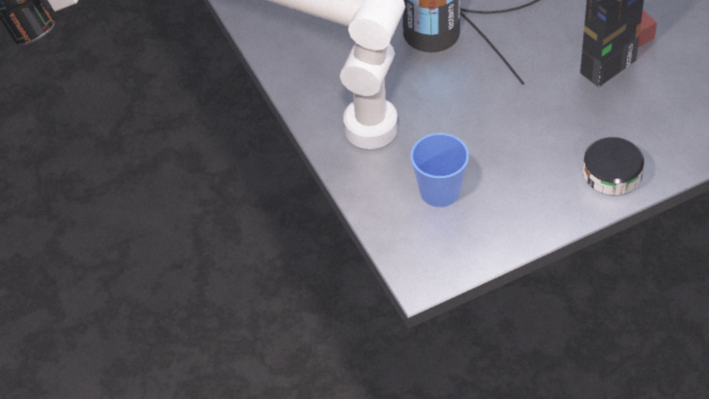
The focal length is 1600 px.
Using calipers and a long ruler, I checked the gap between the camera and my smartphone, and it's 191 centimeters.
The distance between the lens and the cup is 225 centimeters.
